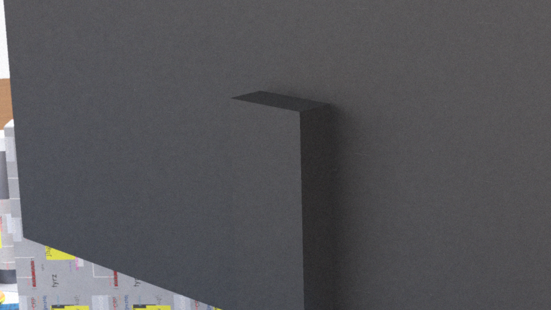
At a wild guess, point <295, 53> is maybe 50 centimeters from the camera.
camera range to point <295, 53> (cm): 69.7
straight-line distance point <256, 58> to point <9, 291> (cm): 55.9
